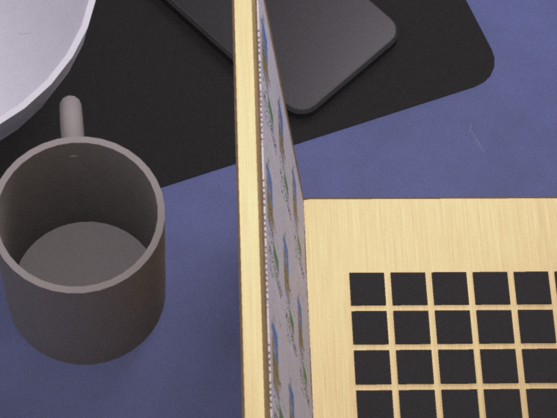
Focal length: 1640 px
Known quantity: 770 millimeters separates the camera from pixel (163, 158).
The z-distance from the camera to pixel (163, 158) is 770 millimeters.
